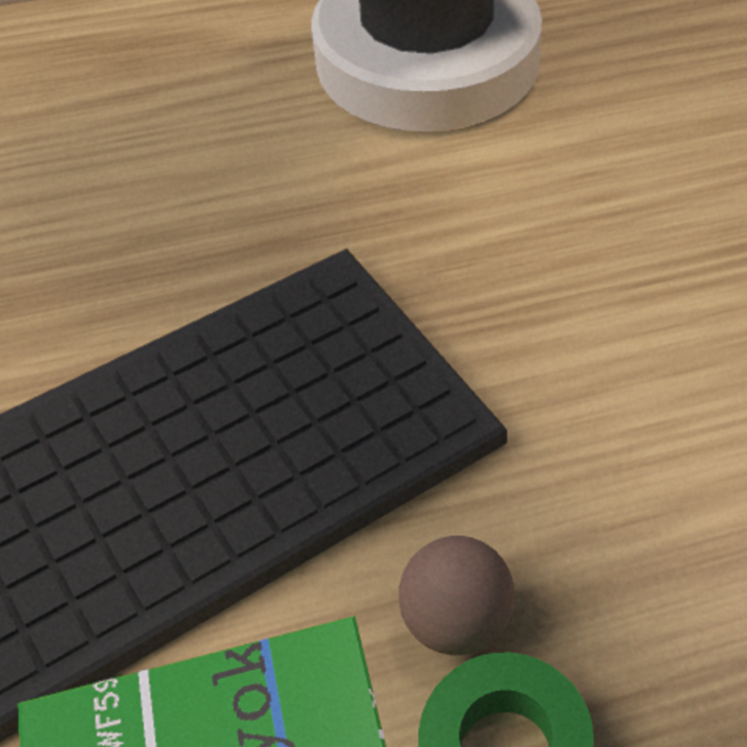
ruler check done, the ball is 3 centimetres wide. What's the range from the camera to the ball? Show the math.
Real size ≈ 3.0 cm (from the question)
Endpoints: (398, 595), (514, 595)
Size in the image = 514 − 398 = 116 px
Focal length ≈ 1210 px
Depth = focal length × real size / size in the image = 1210 × 3.0 / 116 = 31.3 cm
